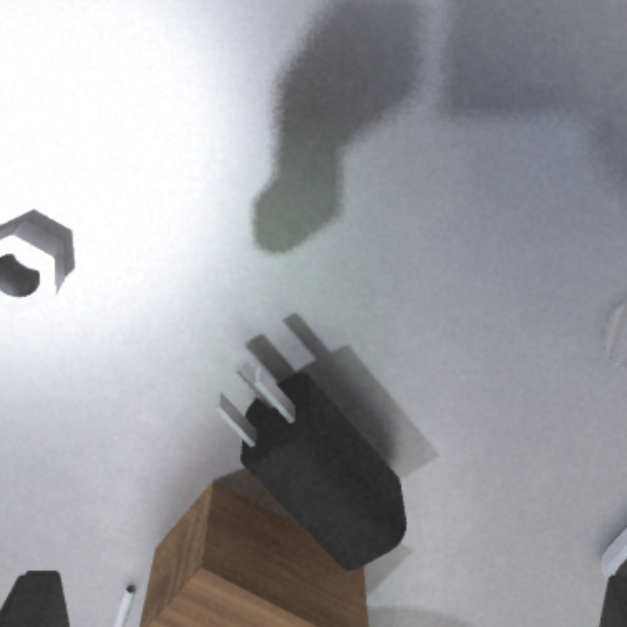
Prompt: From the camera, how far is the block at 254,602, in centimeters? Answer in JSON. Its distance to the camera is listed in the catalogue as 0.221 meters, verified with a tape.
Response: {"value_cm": 22.1}

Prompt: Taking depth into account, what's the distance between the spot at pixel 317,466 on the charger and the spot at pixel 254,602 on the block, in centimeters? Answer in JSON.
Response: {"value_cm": 4.2}

